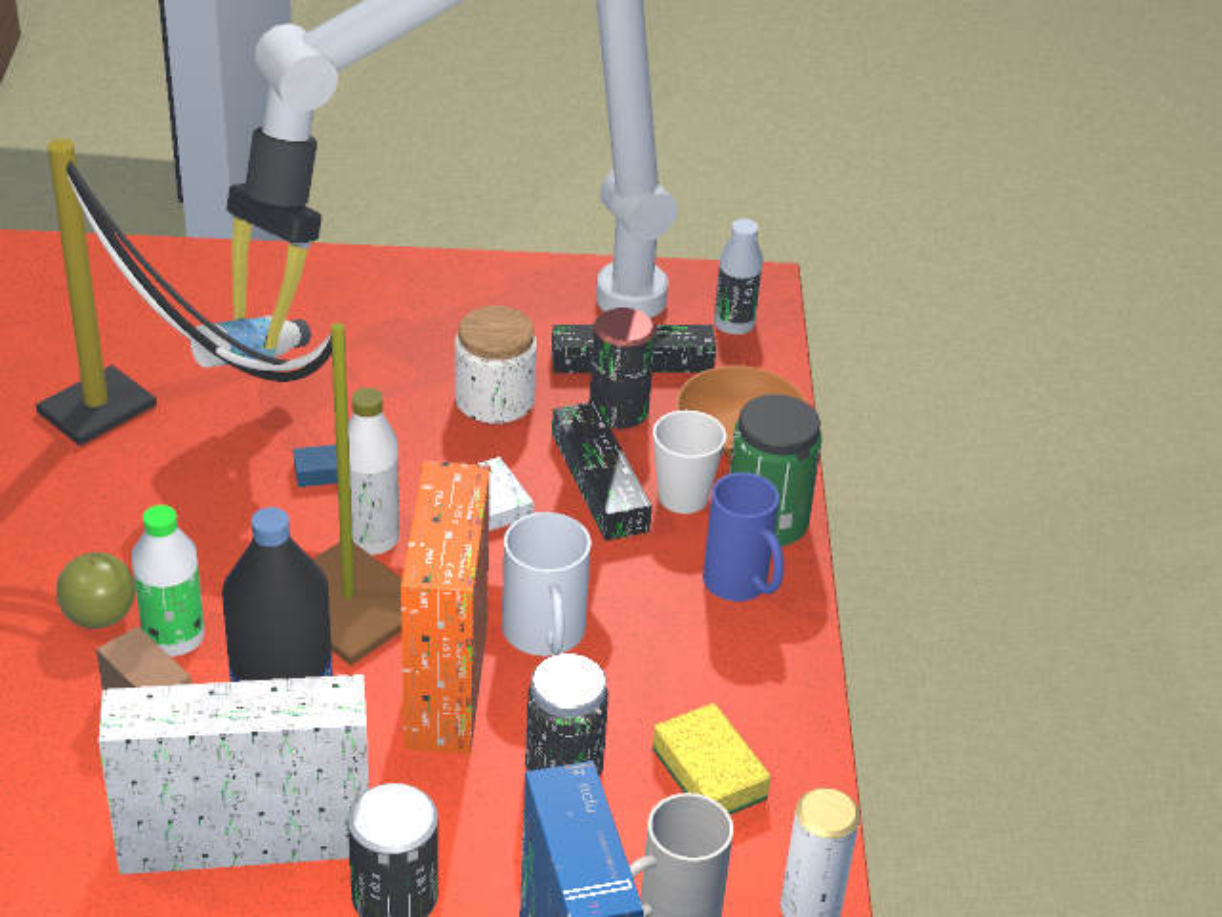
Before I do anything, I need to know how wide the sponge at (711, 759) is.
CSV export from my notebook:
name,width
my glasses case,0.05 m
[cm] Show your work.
Depth ~ 192.8 cm
Opposite edges: (680, 785), (741, 739)
Size in the image = sqrt((741 - 680)**2 + (785 - 739)**2) = 76 px
Focal length ~ 2130 px
Physical size = depth * size in the image / focal length = 192.8 * 76 / 2130 = 6.9 cm
